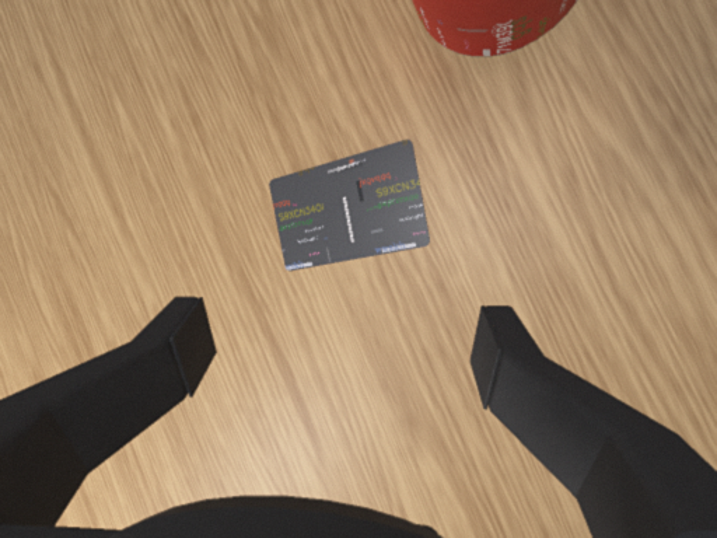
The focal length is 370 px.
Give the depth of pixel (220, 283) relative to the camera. I'd say 237 millimetres.
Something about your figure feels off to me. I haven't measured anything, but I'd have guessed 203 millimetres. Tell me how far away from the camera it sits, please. The depth is 237 millimetres.
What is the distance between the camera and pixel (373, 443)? Depth: 209 millimetres.
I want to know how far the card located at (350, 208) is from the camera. 198 millimetres.
